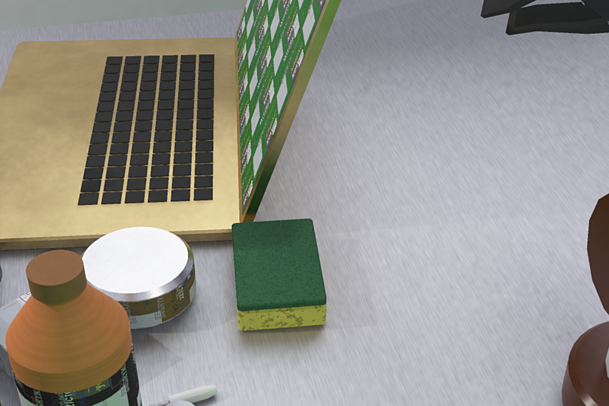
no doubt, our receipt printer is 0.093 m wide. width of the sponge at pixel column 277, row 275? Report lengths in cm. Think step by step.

Depth ≈ 70.8 cm
Edge pixels: (234, 277), (321, 271)
Span in pixels = √((321 − 234)² + (277 − 271)²) = 87 px
Focal length ≈ 950 px
Real span = depth × span in pixels / focal length = 70.8 × 87 / 950 = 6.5 cm
